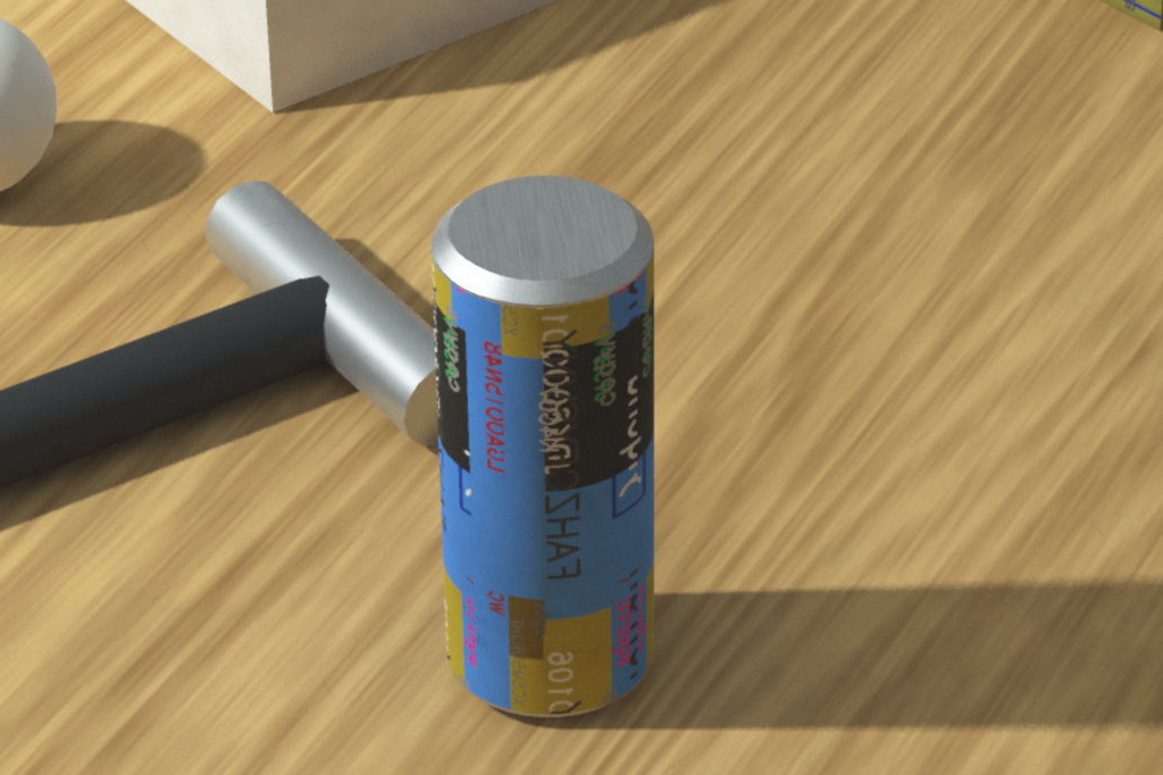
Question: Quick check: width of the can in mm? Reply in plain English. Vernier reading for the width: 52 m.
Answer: I think there's been a mix-up: it looks like 52 mm, not 52 m.

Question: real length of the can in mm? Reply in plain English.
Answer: About 139 mm.

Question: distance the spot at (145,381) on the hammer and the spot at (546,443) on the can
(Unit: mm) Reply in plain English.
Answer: Somewhere around 178 mm.

